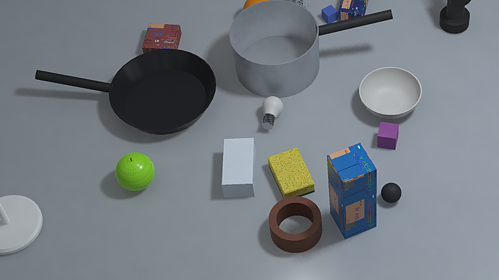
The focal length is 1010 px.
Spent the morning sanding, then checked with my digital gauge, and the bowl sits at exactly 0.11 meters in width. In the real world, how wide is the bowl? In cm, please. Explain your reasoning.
True size = 11.0 cm, as given
So the width is 11.0 cm.
